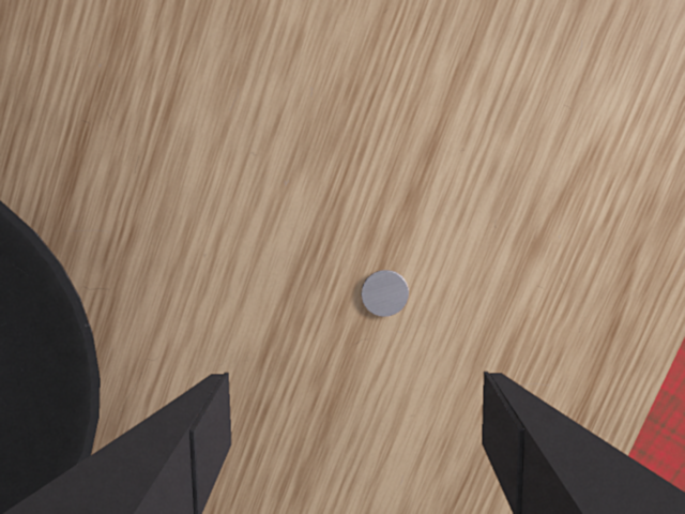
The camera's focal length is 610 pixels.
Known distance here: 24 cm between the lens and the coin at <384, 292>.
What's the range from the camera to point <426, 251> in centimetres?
That's 24 centimetres.
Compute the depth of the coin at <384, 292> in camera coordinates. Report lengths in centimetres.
According to the information above, 24 centimetres.
